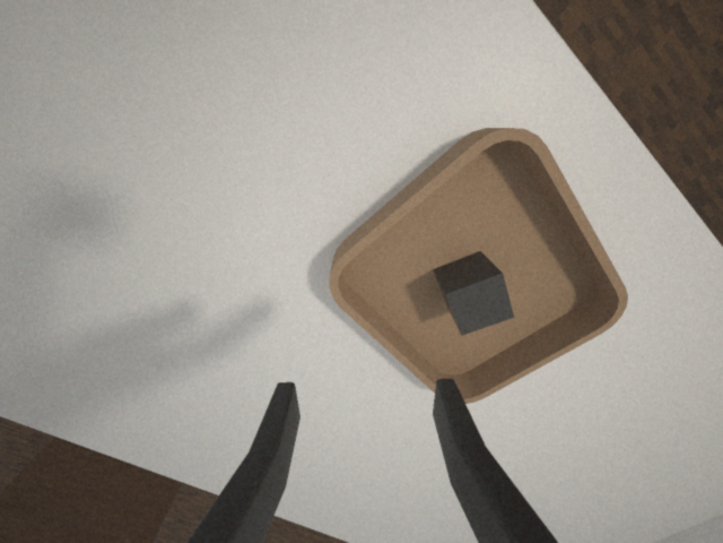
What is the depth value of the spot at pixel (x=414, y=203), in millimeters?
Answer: Around 205mm
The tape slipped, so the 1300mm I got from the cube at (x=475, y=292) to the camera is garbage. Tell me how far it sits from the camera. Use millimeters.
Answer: Around 223mm
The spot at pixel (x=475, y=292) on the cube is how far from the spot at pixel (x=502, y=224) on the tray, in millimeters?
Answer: Around 67mm
